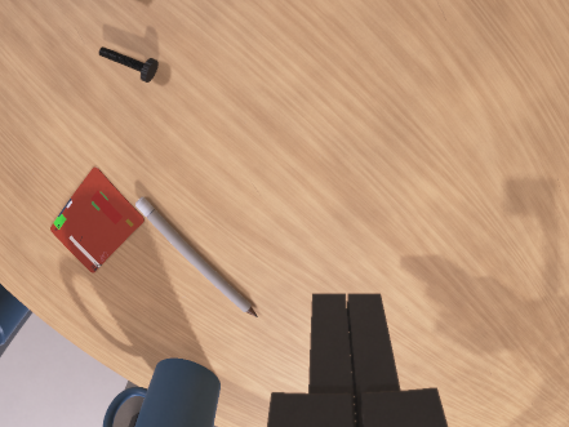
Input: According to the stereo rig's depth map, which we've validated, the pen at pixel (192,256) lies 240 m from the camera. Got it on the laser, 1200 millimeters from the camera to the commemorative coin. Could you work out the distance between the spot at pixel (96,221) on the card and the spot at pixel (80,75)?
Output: 108 millimeters.
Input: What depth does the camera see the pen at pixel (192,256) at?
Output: About 240 millimeters, going by the photo. Is 240 m a typo?
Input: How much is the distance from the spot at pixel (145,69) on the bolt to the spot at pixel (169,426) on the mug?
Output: 265 millimeters.
